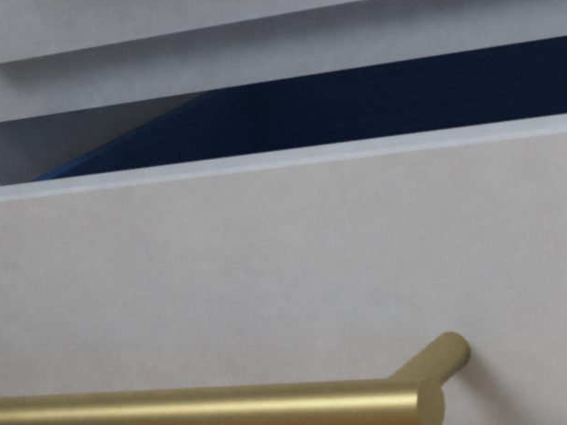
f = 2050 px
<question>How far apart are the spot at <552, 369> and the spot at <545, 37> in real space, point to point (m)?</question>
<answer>0.1</answer>
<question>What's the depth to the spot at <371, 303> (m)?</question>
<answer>0.425</answer>
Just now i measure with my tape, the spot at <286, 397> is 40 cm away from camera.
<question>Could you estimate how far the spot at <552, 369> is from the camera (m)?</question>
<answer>0.407</answer>
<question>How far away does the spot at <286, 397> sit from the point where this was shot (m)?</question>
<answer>0.4</answer>
